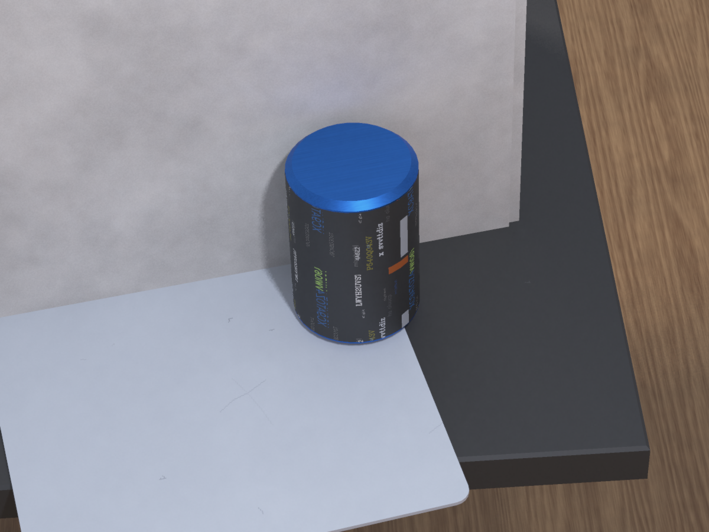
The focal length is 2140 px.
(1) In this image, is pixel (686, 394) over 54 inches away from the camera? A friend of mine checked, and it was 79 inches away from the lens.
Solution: yep
